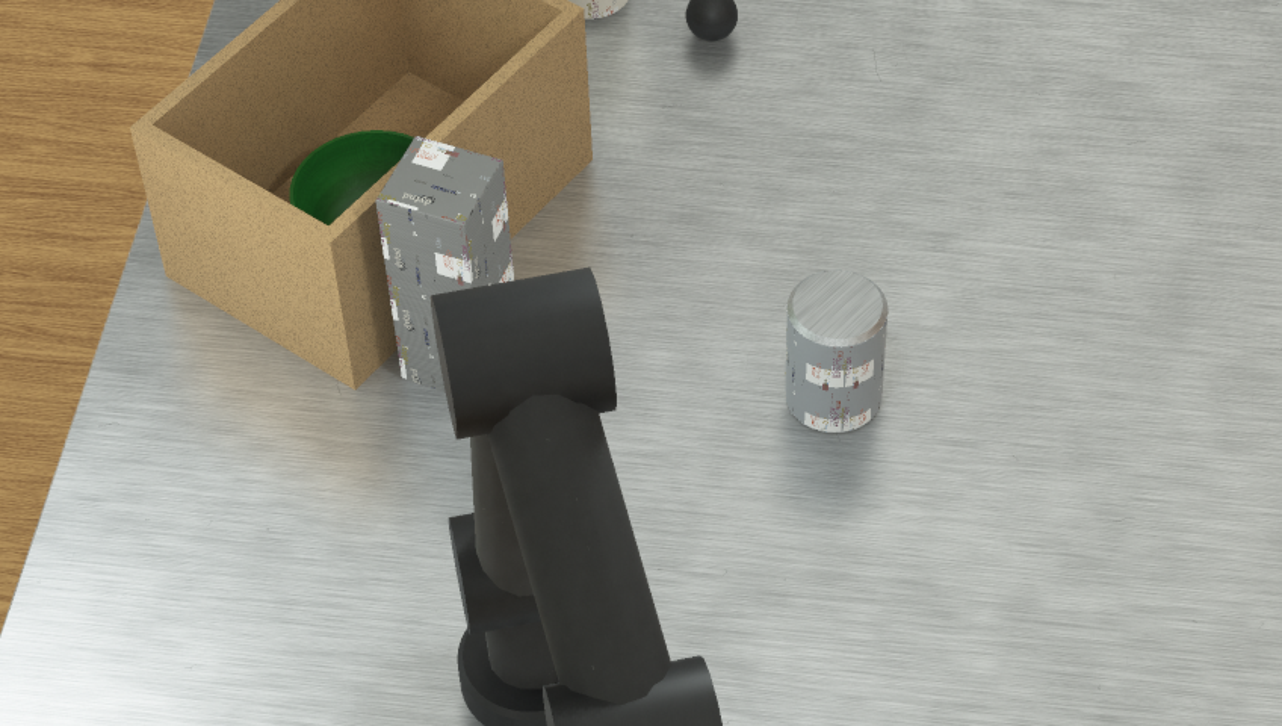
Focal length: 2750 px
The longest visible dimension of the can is 0.12 metres.
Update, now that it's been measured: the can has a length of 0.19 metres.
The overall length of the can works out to 0.19 metres.
